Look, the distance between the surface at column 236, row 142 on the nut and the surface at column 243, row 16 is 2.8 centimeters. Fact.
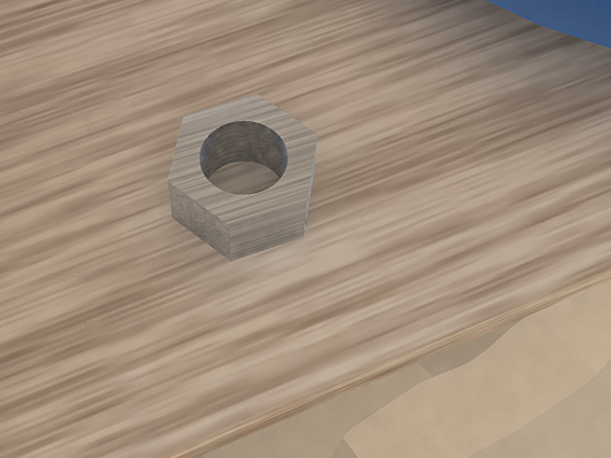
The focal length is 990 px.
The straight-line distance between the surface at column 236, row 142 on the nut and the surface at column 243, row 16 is 2.8 centimeters.
